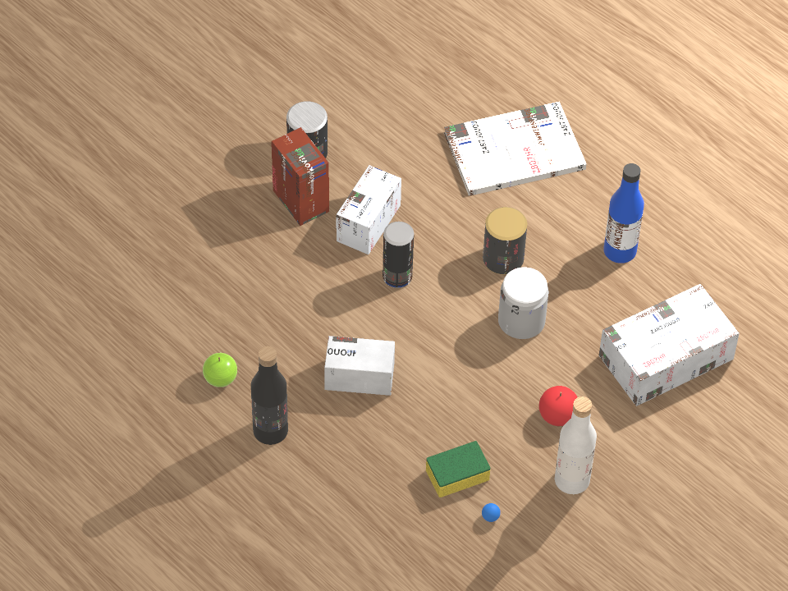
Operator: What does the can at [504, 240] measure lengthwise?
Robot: 0.12 metres.
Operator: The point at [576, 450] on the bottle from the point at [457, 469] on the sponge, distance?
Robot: 0.22 metres.
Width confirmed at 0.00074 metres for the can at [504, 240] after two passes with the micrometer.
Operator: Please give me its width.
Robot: I think there's been a mix-up: it looks like 0.07 metres, not 0.00074 metres.
